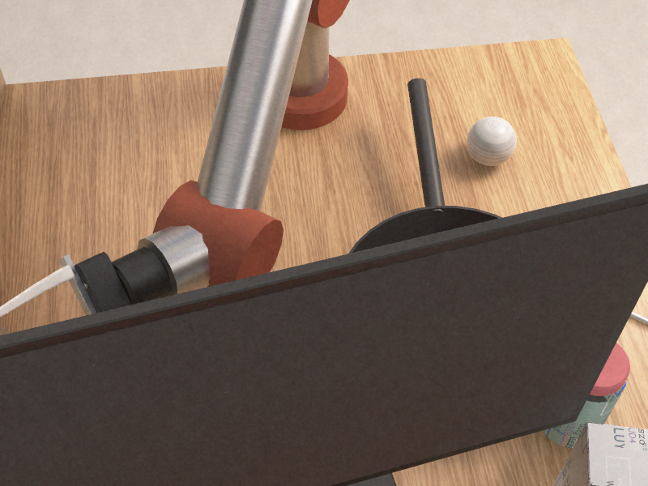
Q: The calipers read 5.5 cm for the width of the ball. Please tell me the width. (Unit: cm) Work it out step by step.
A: Real size ≈ 5.5 cm (from the question)
There's nothing to calculate: the width is 5.5 cm.
